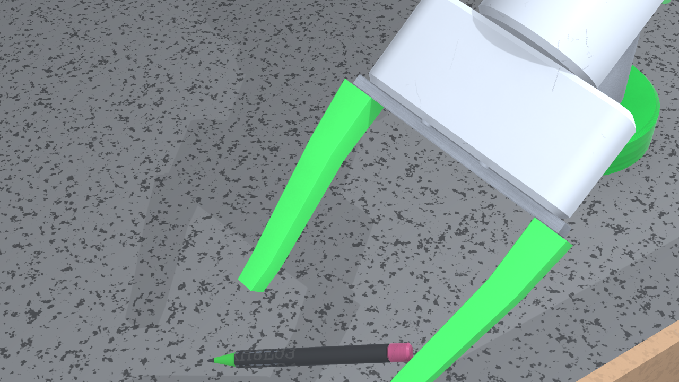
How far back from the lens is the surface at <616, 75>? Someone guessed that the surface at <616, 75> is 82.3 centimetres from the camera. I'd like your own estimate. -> 68.1 centimetres
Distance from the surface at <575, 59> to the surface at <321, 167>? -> 12.9 centimetres
